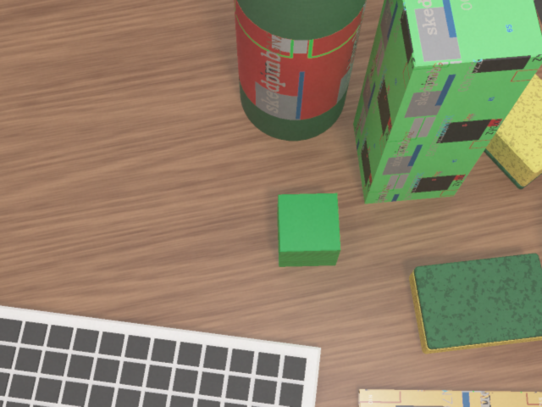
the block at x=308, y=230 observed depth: 56.8 cm
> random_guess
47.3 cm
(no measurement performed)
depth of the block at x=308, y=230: 56.8 cm
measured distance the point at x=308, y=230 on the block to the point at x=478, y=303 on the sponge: 13.3 cm
